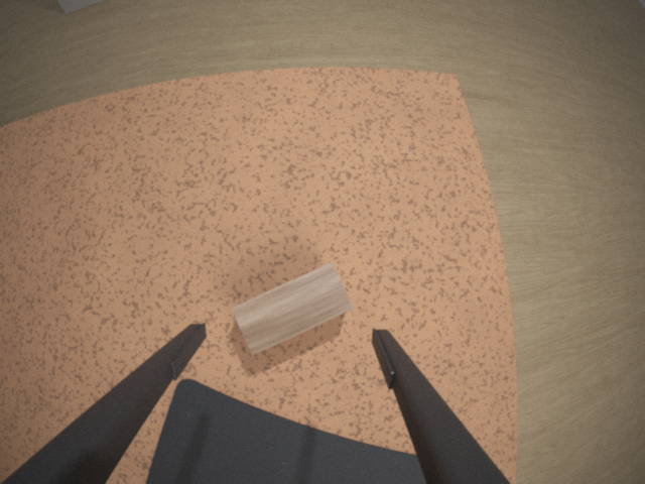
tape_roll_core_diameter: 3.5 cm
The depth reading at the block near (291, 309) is 22 cm.
